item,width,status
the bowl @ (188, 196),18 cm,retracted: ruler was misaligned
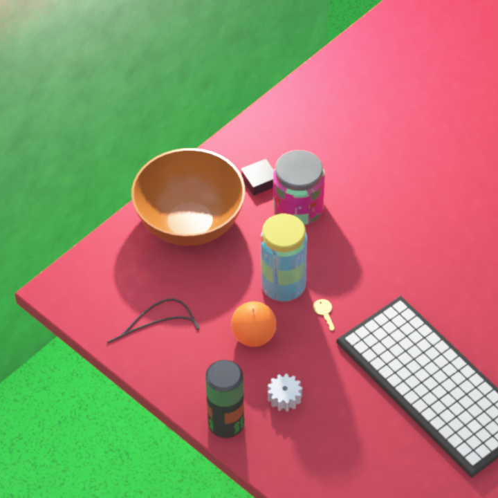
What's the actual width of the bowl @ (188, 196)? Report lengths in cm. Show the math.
Distance from the camera ≈ 260.1 cm
Opposite edges: (132, 197), (243, 197)
Apparent span = 243 - 132 = 111 px
Focal length ≈ 1640 px
True span = distance from the camera × apparent span / focal length = 260.1 × 111 / 1640 = 17.6 cm
